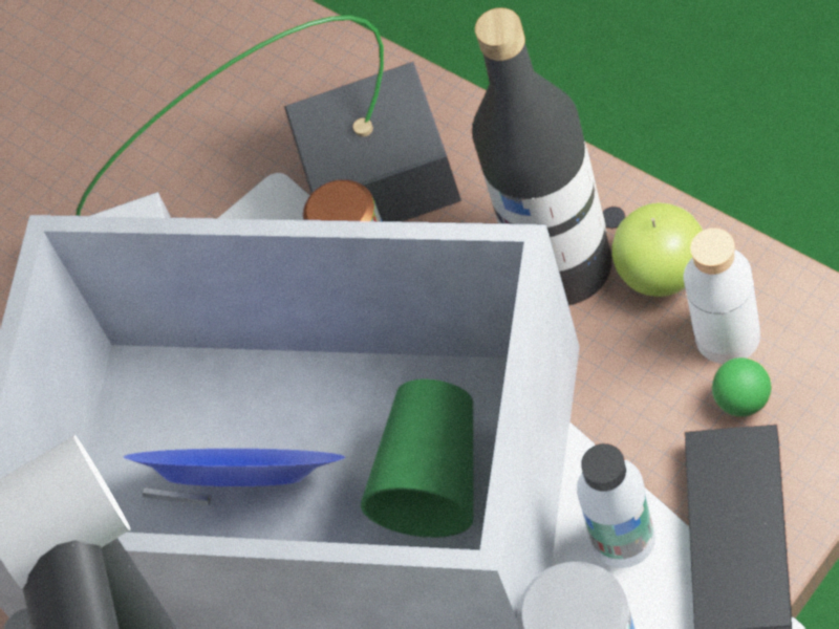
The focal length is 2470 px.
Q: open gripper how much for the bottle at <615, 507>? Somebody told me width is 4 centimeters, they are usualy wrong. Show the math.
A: Distance ≈ 168.3 cm
Opposite edges: (583, 514), (645, 496)
Size in the image = √((645 − 583)² + (514 − 496)²) = 65 px
Real size = distance × size in the image ÷ focal length = 168.3 × 65 ÷ 2470 = 4.4 cm
